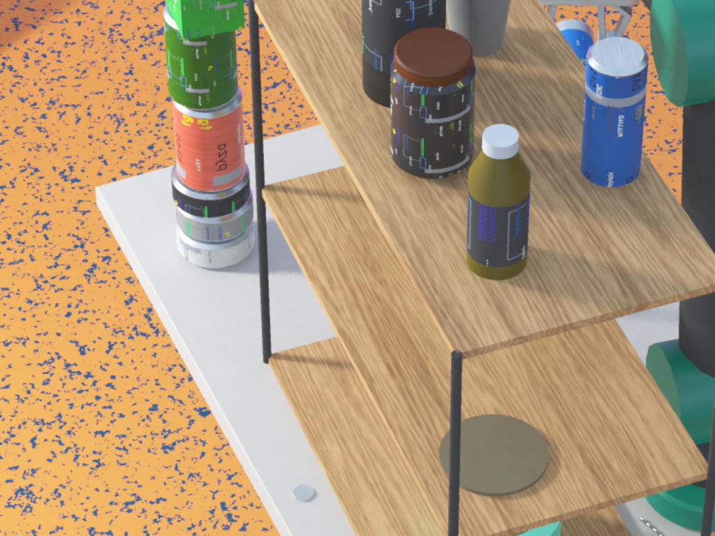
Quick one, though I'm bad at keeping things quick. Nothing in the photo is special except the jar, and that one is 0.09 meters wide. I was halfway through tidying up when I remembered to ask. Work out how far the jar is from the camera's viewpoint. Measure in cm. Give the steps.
Real size ≈ 9.0 cm (your figure)
Opposite edges: (390, 103), (474, 103)
Apparent size = 474 − 390 = 84 px
Focal length ≈ 2980 px
Depth = focal length × real size / apparent size = 2980 × 9.0 / 84 = 319.3 cm
